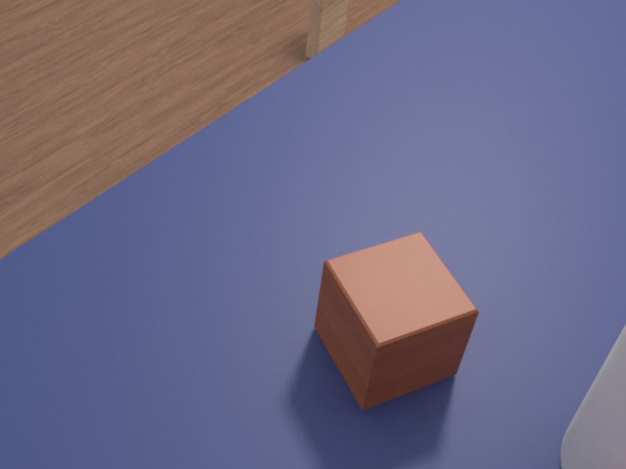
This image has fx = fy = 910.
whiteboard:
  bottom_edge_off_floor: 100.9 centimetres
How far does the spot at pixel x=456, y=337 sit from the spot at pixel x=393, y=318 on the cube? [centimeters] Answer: 3.4 centimetres
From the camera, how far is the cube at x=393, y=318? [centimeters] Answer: 36.9 centimetres
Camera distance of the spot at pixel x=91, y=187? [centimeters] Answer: 169.9 centimetres
